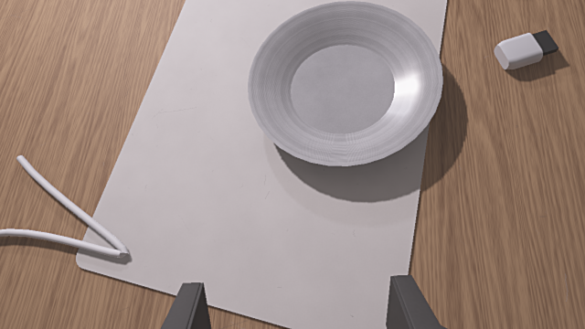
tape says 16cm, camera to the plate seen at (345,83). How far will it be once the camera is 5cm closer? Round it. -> 11cm
